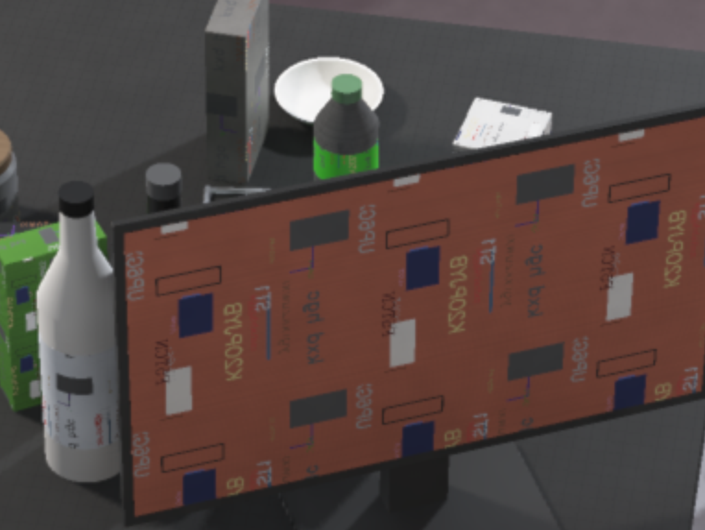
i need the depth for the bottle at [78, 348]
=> It's roughly 3.26 metres from the lens.
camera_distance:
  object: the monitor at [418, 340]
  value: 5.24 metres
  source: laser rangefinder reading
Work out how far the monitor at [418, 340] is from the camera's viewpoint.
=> According to the information above, 5.24 metres.
